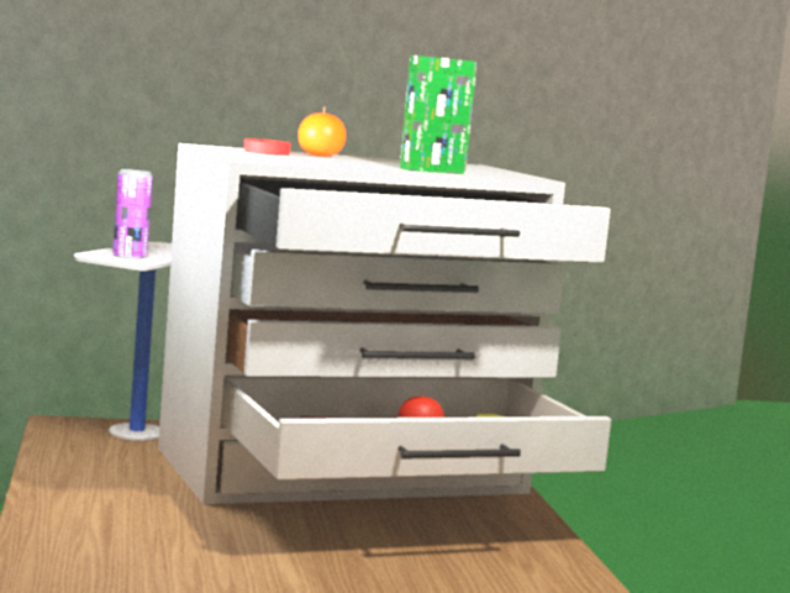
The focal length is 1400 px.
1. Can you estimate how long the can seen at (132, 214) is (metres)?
~0.13 m
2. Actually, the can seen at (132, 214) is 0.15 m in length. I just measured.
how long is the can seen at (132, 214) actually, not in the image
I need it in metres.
0.15 m
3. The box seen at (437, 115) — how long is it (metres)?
~0.18 m
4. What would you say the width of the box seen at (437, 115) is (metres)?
~0.11 m
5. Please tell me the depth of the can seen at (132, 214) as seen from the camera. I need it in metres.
~2.38 m
